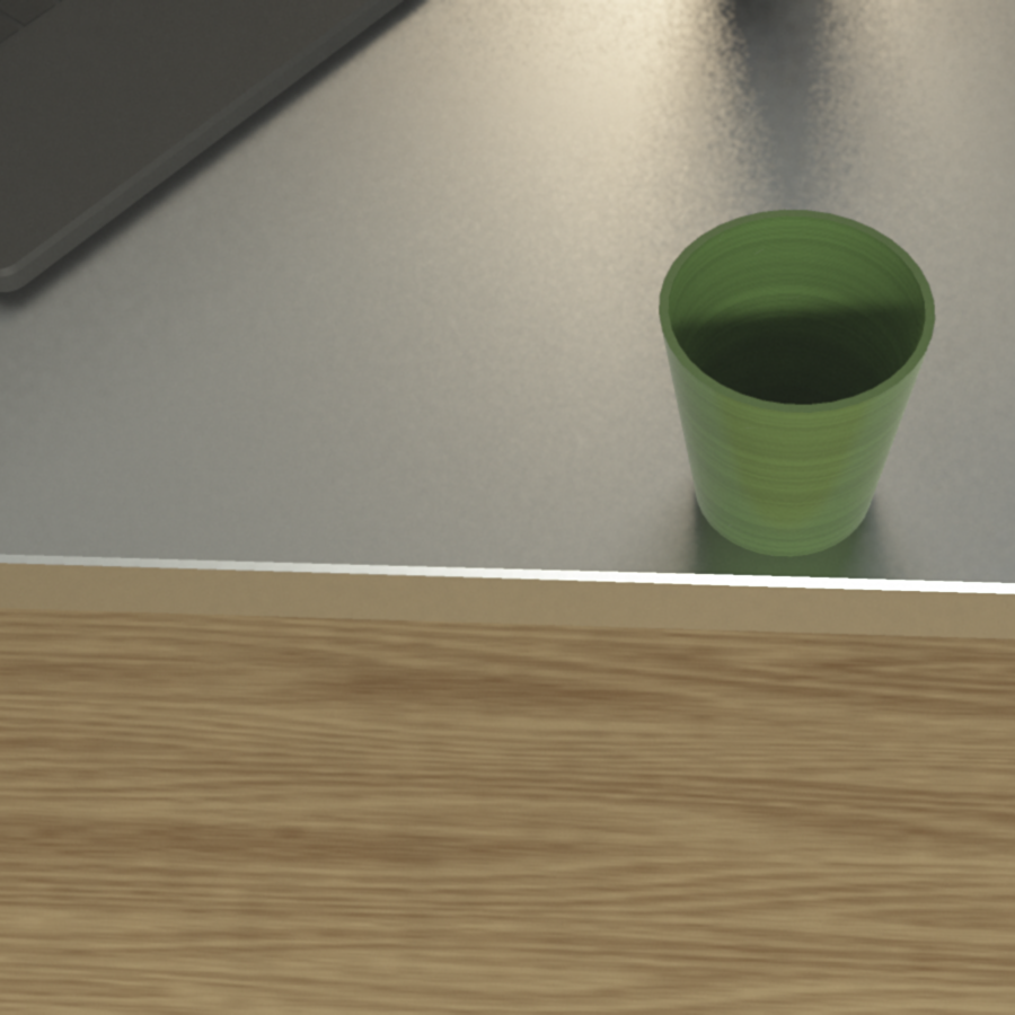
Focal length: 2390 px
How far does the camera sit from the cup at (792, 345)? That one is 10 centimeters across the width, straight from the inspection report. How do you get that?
Actual size ≈ 10.0 cm (as stated)
Opposite edges: (662, 333), (901, 421)
Size in pixels = sqrt((901 - 662)^2 + (421 - 333)^2) = 255 px
Depth = focal length * actual size / size in pixels = 2390 * 10.0 / 255 = 93.7 cm
